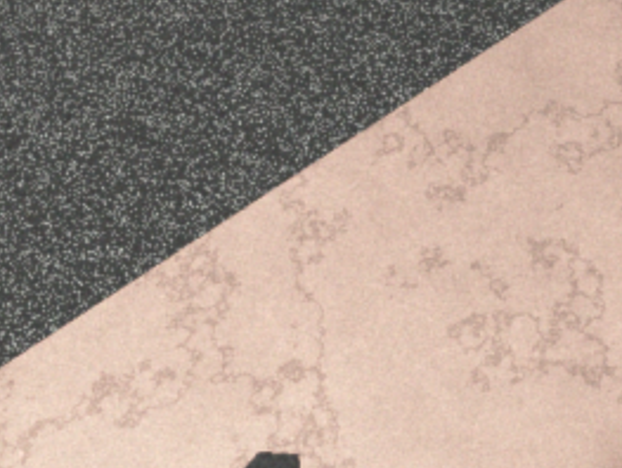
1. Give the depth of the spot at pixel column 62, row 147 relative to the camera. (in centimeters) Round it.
Roughly 203 centimetres.
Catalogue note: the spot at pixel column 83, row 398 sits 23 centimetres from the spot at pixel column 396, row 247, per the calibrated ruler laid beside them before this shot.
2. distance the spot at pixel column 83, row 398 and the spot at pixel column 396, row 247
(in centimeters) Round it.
23 centimetres.
